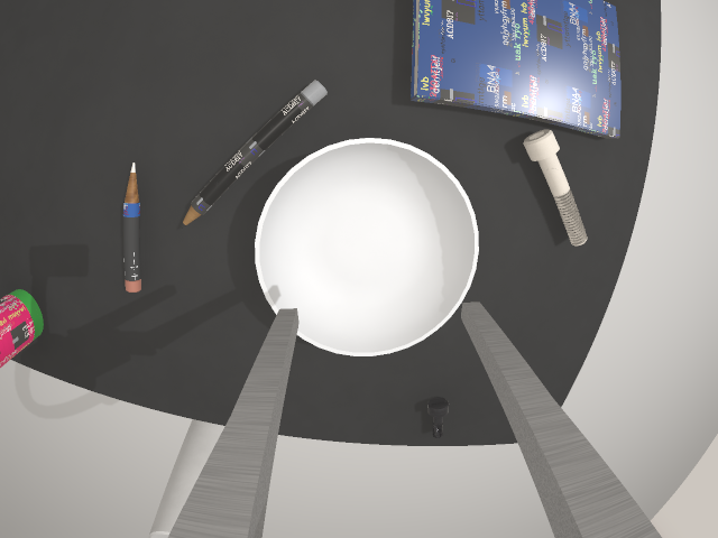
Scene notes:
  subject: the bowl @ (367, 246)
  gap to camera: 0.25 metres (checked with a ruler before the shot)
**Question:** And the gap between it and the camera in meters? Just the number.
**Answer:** 0.25

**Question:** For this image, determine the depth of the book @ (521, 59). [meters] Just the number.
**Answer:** 0.205

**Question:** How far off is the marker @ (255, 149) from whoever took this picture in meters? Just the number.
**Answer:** 0.214

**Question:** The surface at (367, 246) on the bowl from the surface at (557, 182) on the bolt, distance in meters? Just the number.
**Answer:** 0.153

